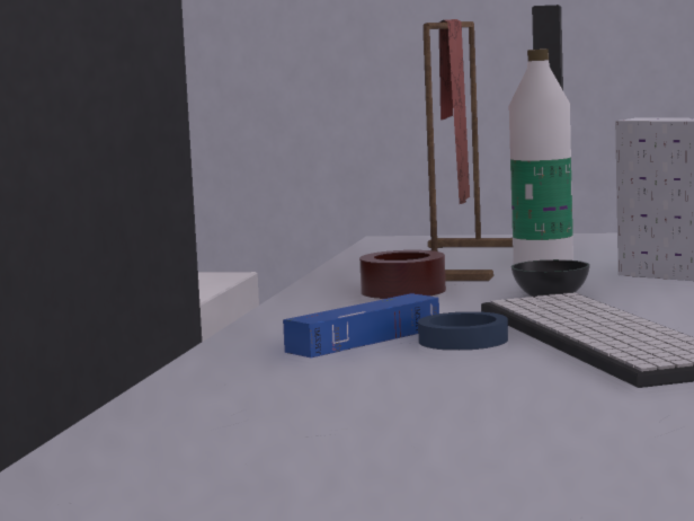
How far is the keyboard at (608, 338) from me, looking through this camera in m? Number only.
1.62
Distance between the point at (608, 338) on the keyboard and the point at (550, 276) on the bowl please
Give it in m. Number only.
0.31
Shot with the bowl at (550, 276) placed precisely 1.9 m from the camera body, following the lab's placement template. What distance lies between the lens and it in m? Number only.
1.9
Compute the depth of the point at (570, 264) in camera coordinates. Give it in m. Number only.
1.98
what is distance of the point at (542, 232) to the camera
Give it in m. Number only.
2.18
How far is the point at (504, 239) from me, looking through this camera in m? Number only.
2.4
